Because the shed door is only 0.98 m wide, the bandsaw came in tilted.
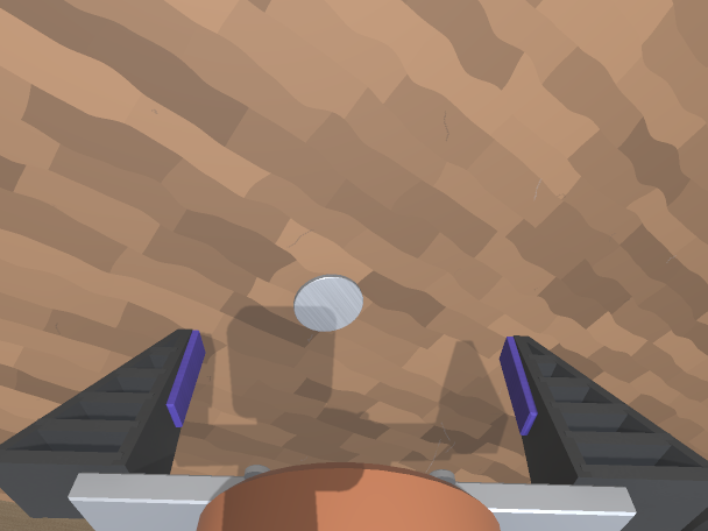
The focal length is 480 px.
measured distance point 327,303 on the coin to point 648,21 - 0.12 m
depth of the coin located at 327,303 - 0.16 m
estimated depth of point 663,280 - 0.19 m
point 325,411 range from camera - 0.2 m
